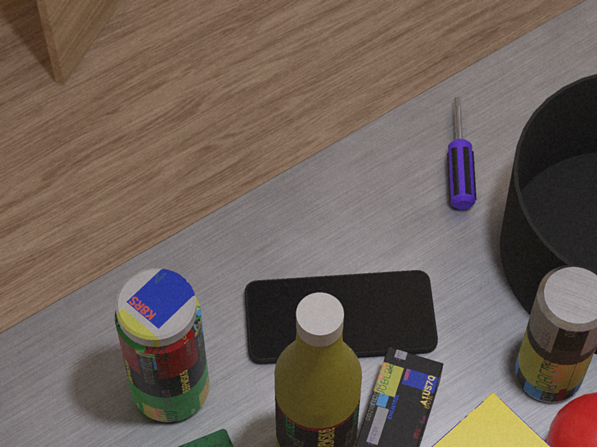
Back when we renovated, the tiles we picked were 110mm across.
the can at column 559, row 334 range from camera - 1071mm.
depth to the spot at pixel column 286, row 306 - 1206mm.
